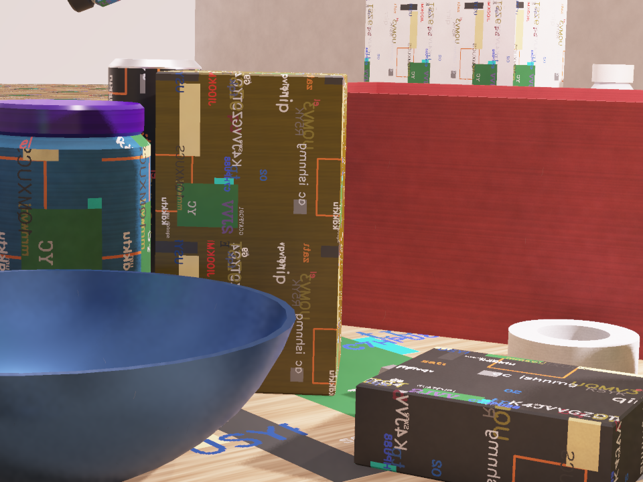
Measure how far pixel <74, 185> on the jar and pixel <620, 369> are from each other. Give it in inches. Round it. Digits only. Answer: 10
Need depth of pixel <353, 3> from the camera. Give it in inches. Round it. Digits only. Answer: 193
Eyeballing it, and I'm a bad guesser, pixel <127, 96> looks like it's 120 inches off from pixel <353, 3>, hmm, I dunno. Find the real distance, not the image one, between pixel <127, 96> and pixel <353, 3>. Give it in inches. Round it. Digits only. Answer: 169
